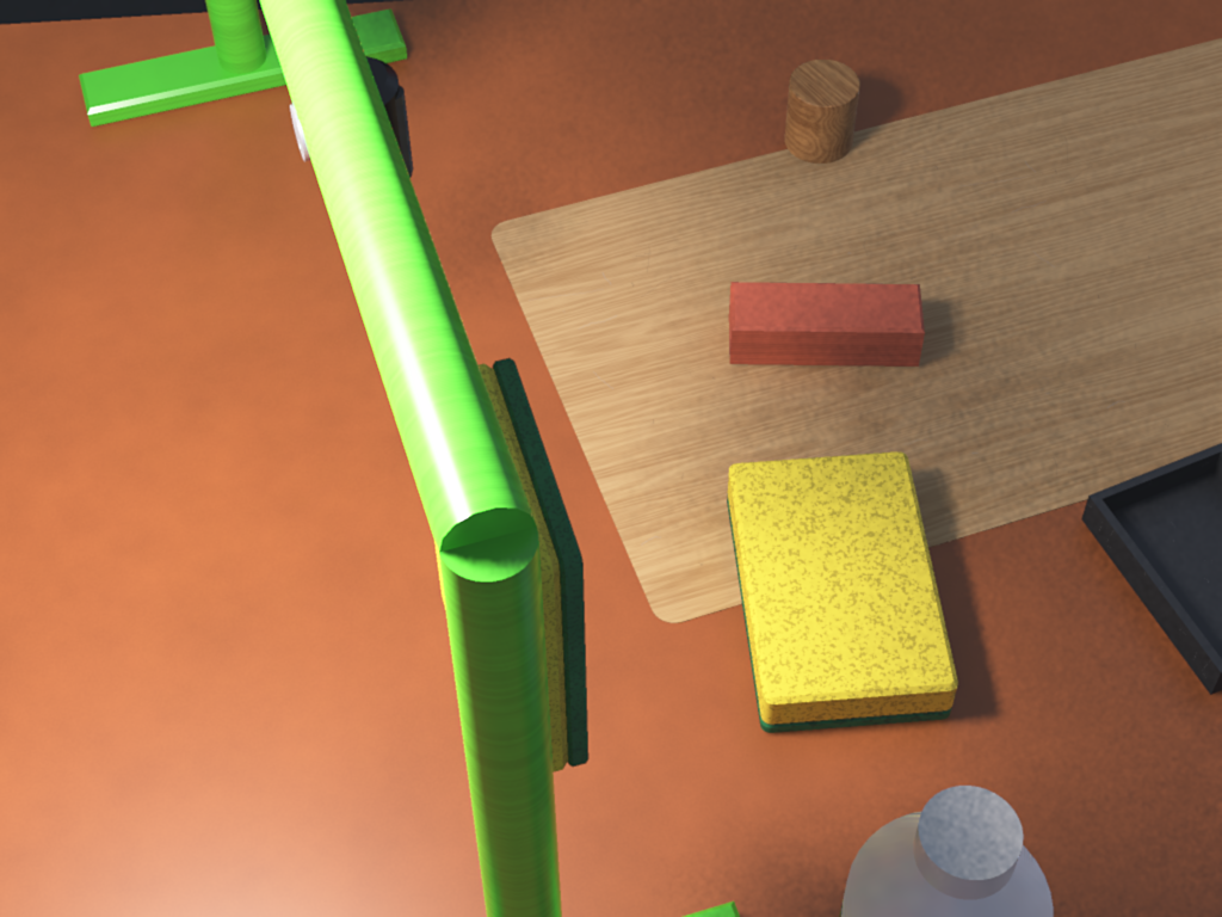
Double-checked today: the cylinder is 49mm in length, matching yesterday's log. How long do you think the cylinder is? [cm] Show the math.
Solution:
Actual size ≈ 4.9 cm (as stated)
Answer: 4.9 cm
